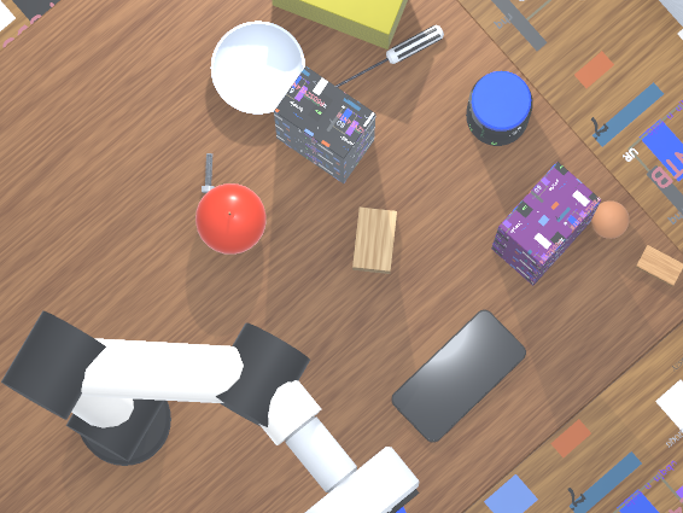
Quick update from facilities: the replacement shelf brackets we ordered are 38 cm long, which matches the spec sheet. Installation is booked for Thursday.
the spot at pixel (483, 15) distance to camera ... 456 cm
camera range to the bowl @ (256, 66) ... 383 cm
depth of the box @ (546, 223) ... 363 cm
